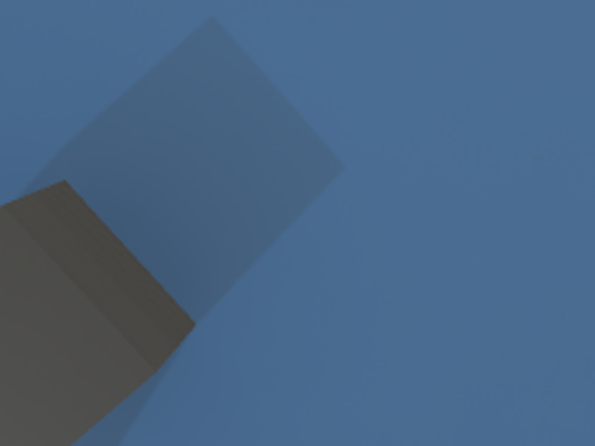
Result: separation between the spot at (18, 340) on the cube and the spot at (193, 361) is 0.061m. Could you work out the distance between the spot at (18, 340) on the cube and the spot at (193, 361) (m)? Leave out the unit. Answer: 0.061
